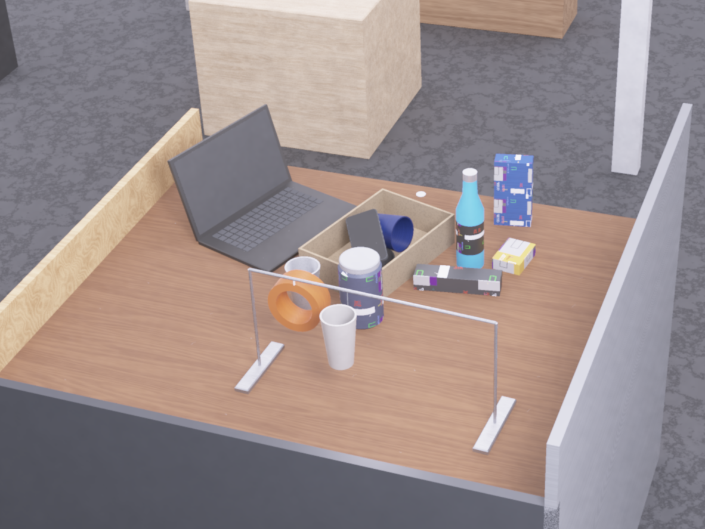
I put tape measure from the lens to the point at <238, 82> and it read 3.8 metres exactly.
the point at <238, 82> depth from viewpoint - 3.8 metres
